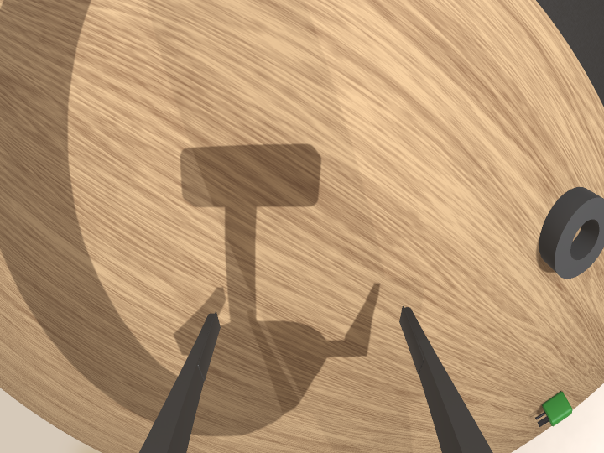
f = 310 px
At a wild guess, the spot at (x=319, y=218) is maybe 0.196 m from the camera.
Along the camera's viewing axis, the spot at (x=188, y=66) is 0.125 m out.
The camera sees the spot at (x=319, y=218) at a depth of 0.161 m.
